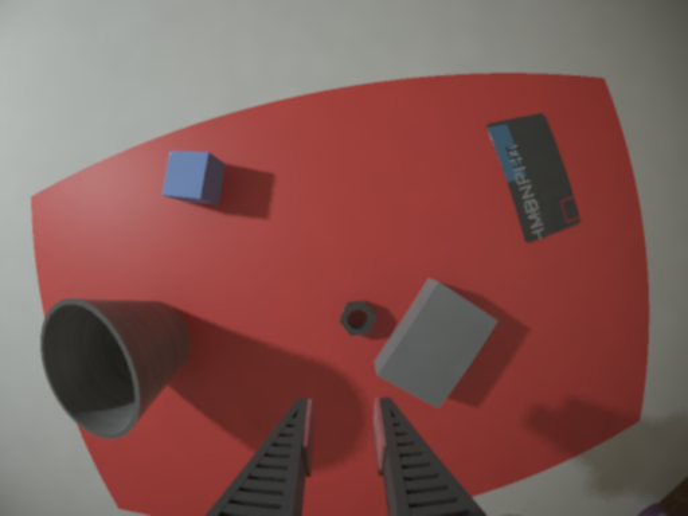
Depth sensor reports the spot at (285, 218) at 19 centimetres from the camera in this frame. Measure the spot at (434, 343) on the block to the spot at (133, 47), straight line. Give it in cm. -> 30.6 cm
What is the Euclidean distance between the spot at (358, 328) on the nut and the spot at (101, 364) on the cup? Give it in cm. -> 16.3 cm
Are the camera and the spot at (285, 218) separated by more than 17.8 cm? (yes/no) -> yes
